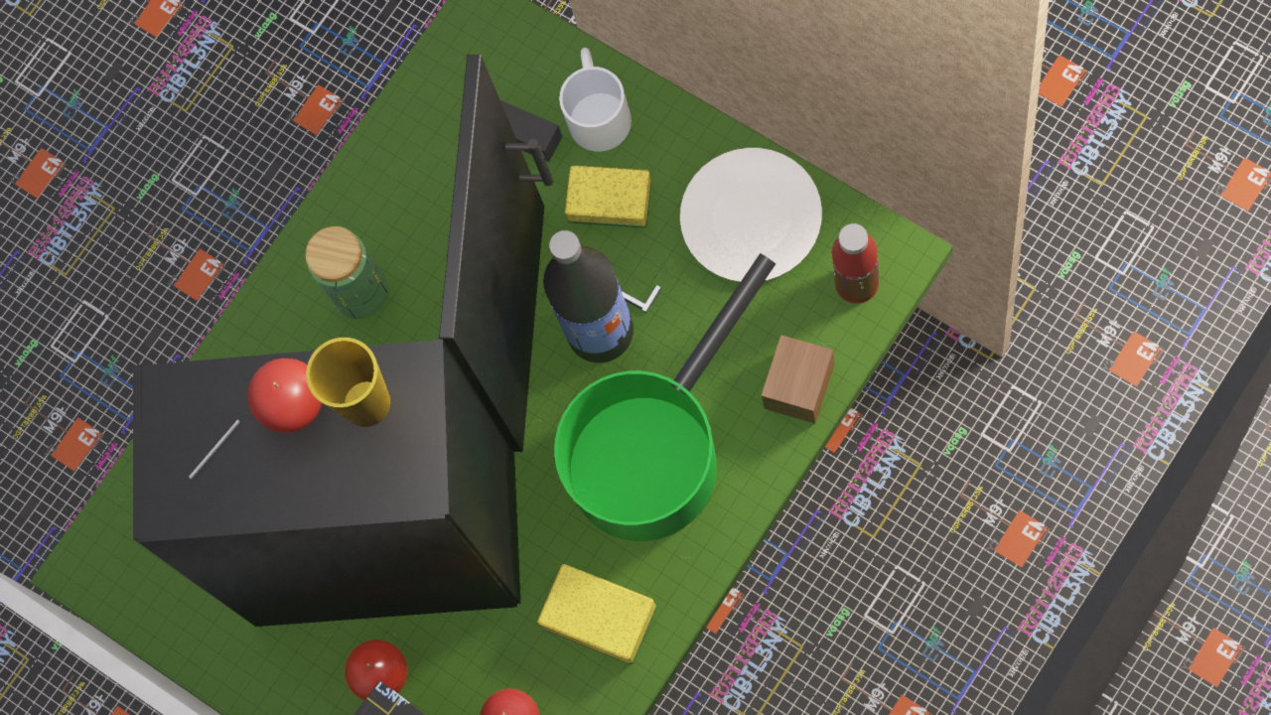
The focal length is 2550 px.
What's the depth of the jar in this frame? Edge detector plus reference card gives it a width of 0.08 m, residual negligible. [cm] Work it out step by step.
Physical span = 8.0 cm (from the question)
Endpoints: (322, 288), (371, 256)
Apparent span = √((371 - 322)² + (288 - 256)²) = 59 px
Depth = focal length · physical span / apparent span = 2550 · 8.0 / 59 = 345.8 cm
